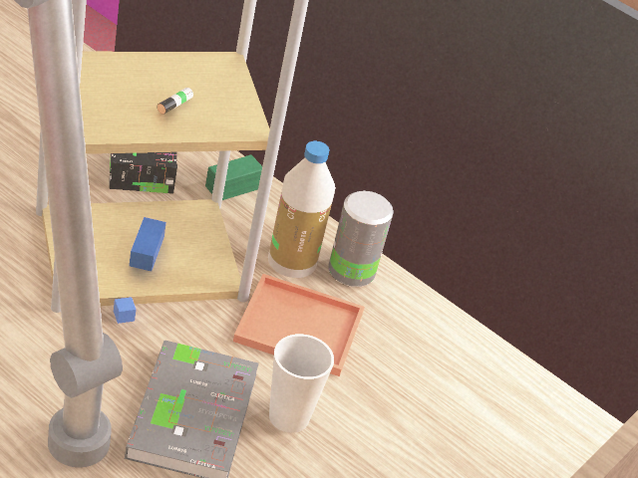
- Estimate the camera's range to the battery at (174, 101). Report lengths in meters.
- 1.63 m
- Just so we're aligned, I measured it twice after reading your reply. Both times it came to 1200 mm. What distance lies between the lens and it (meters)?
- 1.2 m
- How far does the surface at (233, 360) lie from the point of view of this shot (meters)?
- 1.24 m
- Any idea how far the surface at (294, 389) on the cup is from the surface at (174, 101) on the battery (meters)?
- 0.27 m
